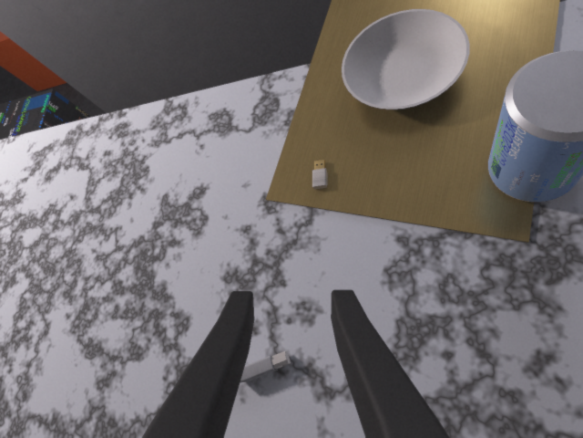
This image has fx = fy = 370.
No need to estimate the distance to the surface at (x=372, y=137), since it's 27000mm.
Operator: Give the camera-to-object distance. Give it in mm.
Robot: That 27000mm doesn't fit this picture. I'd estimate 416mm.
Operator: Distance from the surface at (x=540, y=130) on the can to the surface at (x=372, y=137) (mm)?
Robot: Roughly 187mm
